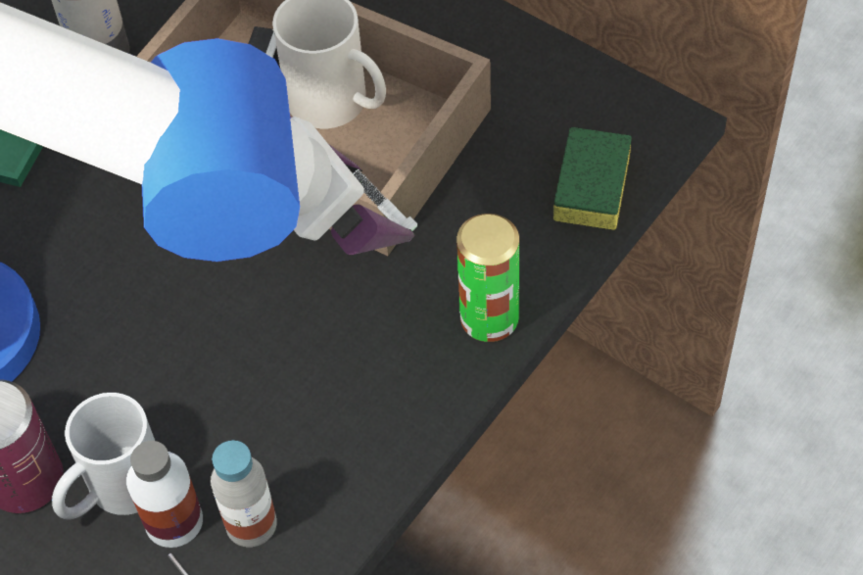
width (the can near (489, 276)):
0.05 metres.
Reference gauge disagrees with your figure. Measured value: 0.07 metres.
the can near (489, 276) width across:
0.07 metres.
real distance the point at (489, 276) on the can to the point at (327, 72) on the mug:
0.4 metres.
